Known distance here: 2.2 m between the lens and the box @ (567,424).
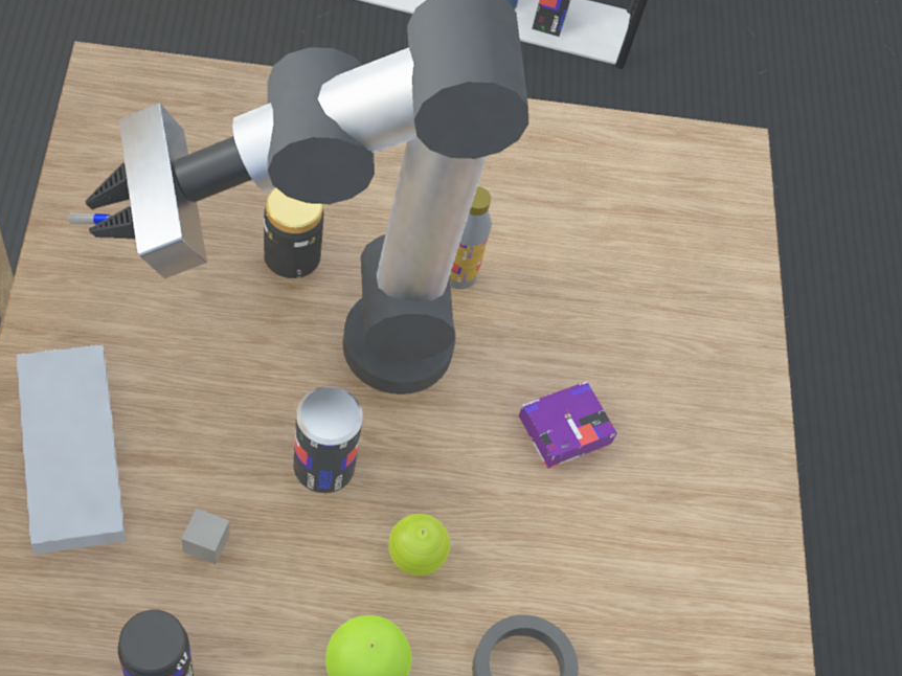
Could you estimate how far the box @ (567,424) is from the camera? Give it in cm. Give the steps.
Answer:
Depth ≈ 220.0 cm (from the question)
No estimate is needed, so the answer is 220.0 cm.
